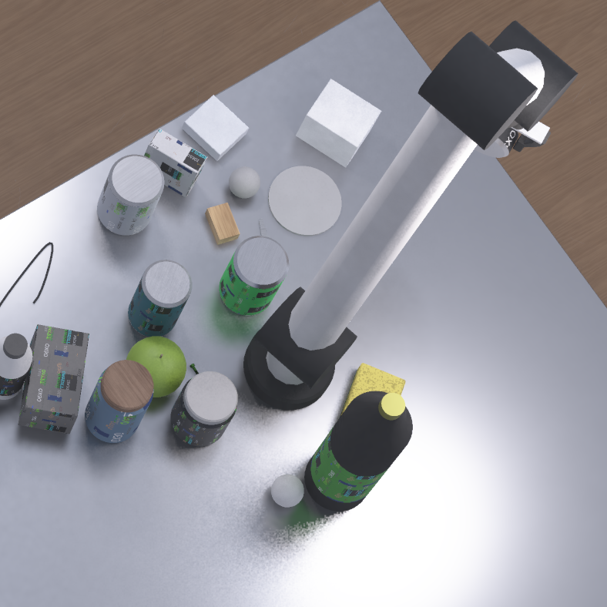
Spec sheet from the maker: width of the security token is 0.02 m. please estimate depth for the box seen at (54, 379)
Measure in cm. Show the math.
Actual size: about 7.1 cm
Endpoints: (27, 375), (81, 383)
Apparent size = sqrt((81 - 27)^2 + (383 - 375)^2) = 55 px
Focal length: about 3040 px
Distance = focal length * actual size / apparent size = 3040 * 7.1 / 55 = 392.4 cm
